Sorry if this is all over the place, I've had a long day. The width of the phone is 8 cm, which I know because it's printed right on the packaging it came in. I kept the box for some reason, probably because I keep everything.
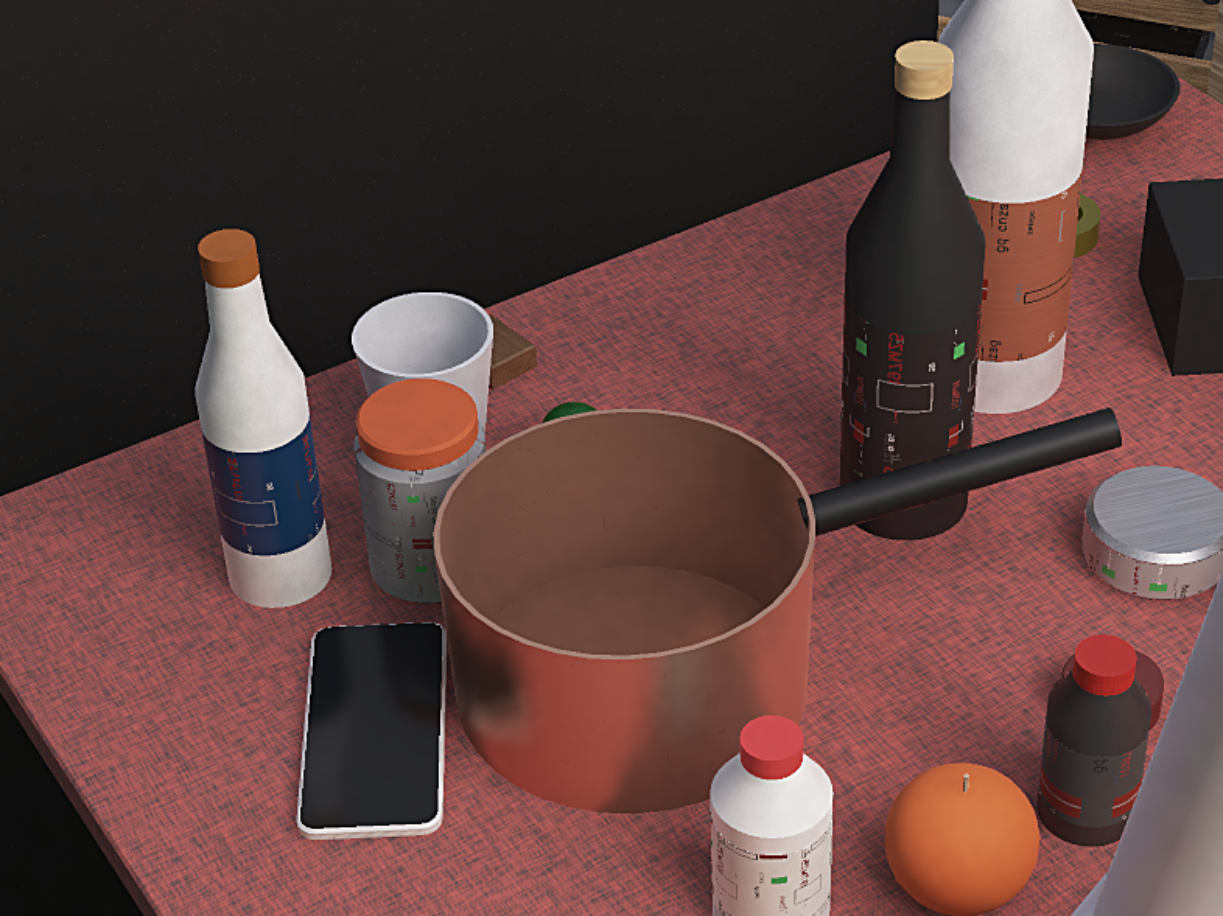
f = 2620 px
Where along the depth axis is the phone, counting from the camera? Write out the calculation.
Physical size = 8.0 cm (your figure)
Endpoints: (304, 729), (444, 732)
Apparent size = sqrt((444 - 304)**2 + (732 - 729)**2) = 140 px
Depth = focal length * physical size / apparent size = 2620 * 8.0 / 140 = 149.7 cm
